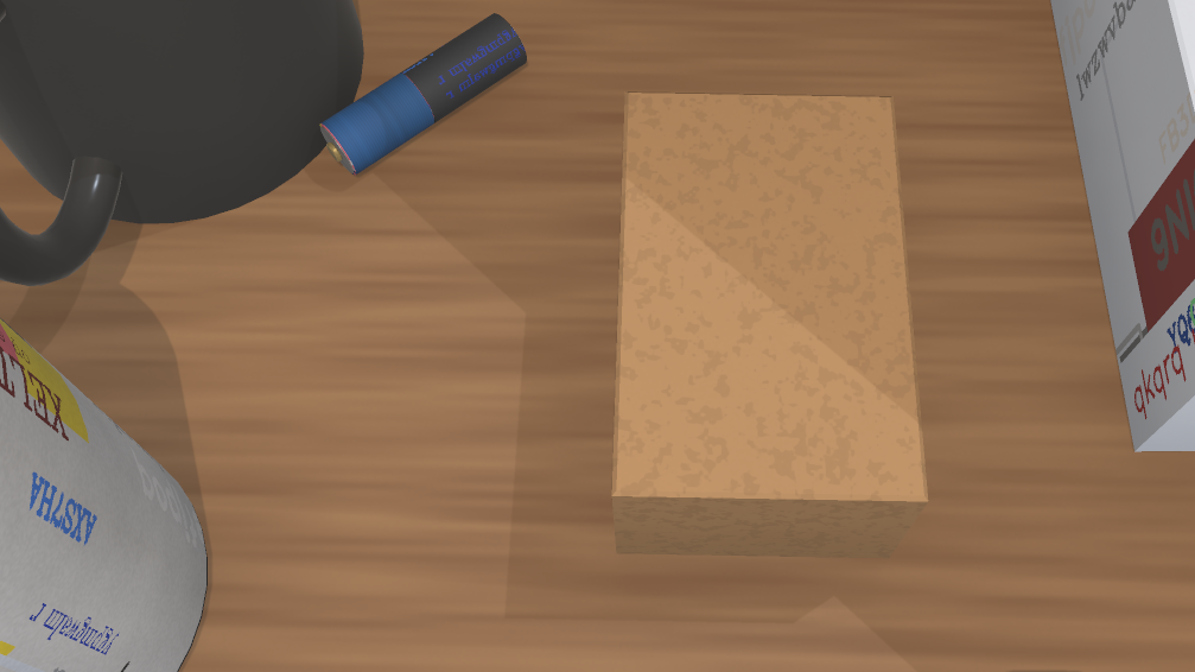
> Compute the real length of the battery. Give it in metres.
Roughly 0.052 m
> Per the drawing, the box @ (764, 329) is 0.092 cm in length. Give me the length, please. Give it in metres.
About 0.092 m, going by the photo. Is 0.092 cm a typo?
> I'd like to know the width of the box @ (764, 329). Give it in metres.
Roughly 0.055 m
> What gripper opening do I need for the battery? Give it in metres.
Roughly 0.014 m
